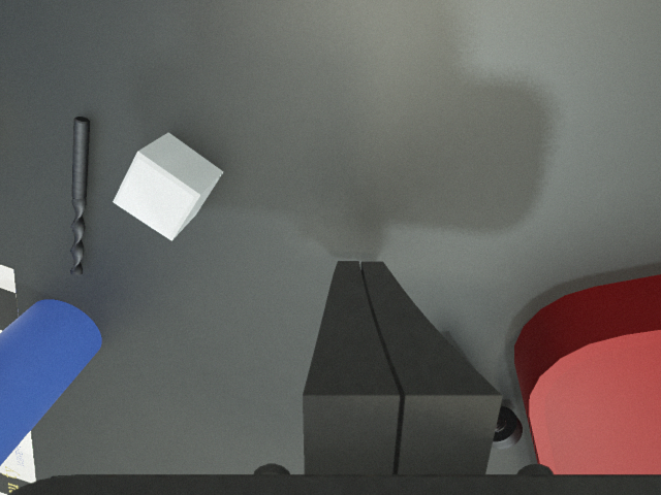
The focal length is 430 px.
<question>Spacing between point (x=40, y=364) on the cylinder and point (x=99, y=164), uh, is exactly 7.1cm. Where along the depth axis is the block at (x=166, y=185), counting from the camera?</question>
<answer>about 10.9cm</answer>
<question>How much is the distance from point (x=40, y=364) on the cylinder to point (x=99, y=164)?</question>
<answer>7.1cm</answer>
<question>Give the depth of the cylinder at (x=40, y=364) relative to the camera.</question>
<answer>about 14.4cm</answer>
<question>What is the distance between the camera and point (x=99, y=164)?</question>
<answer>about 12.9cm</answer>
